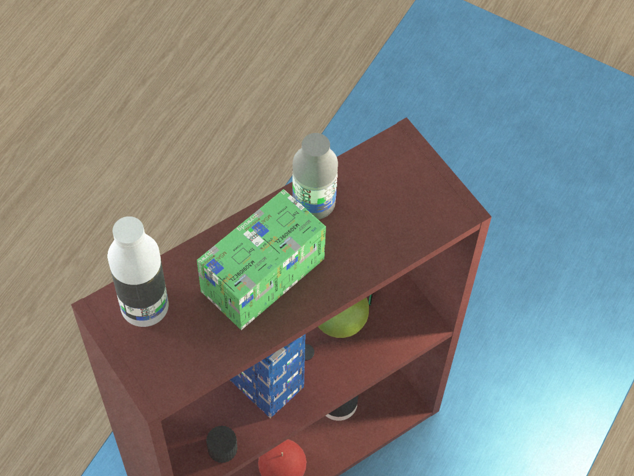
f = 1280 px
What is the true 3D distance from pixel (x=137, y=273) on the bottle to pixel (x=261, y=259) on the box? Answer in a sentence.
That's roughly 0.14 m.
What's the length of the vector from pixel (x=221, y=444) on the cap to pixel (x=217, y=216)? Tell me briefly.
Estimated: 1.36 m.
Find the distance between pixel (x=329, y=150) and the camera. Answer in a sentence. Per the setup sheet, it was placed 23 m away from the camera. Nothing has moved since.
About 1.34 m, going by the photo. Is 23 m a typo?
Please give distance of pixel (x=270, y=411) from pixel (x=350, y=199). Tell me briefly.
Just about 0.32 m.
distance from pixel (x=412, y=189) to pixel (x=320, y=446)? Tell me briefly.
Looks like 0.58 m.
